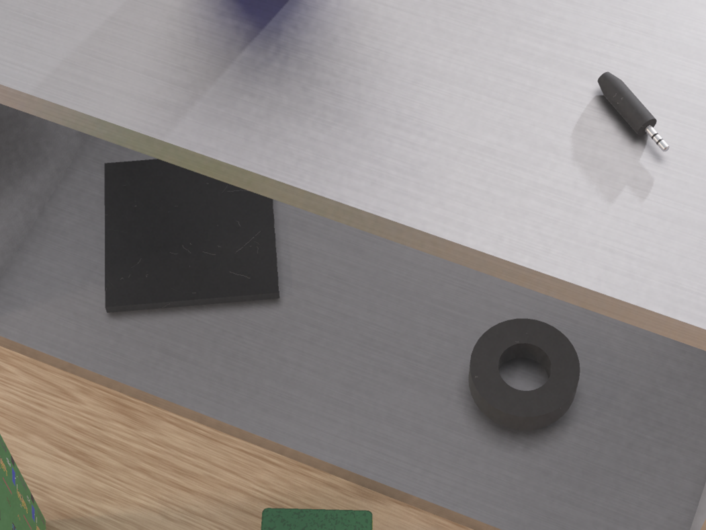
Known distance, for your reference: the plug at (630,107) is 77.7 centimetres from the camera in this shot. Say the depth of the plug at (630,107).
77.7 centimetres

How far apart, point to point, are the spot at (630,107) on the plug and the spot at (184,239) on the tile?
46 centimetres

